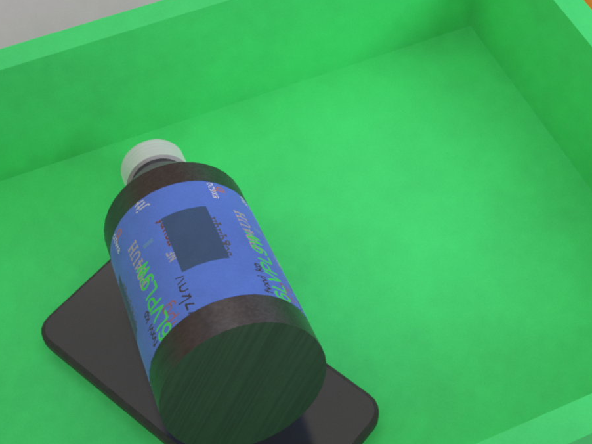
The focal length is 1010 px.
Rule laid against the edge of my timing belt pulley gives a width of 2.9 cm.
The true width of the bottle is 6 cm.
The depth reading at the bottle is 35 cm.
